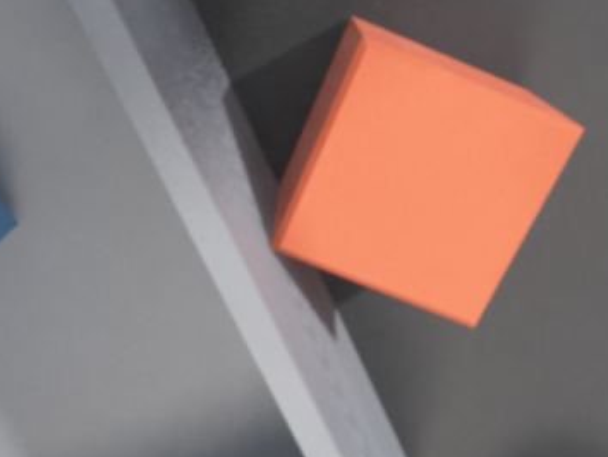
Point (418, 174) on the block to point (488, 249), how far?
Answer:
roughly 1.9 centimeters
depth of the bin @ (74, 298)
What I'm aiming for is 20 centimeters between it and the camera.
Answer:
18.8 centimeters from the camera.
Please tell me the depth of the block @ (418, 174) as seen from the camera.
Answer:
13.7 centimeters, roughly.
